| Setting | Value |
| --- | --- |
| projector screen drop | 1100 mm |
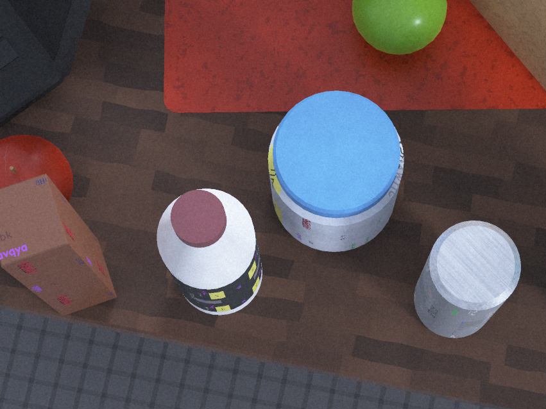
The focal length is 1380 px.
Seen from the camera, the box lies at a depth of 742 mm.
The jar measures 82 mm across.
